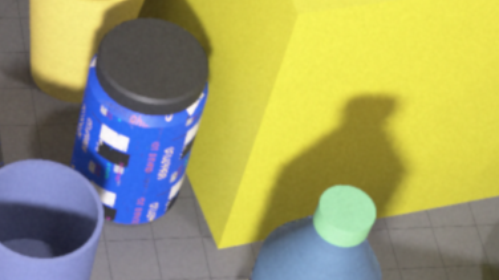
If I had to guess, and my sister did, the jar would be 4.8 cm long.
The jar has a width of 7.2 cm.
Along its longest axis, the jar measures 13.5 cm.
